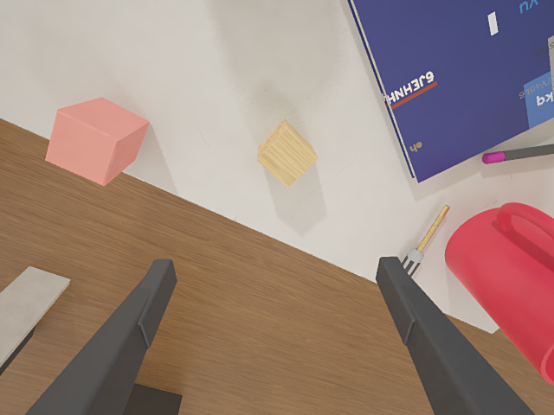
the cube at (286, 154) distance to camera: 20.1cm
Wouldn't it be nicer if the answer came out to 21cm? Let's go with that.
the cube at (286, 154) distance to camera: 20.1cm
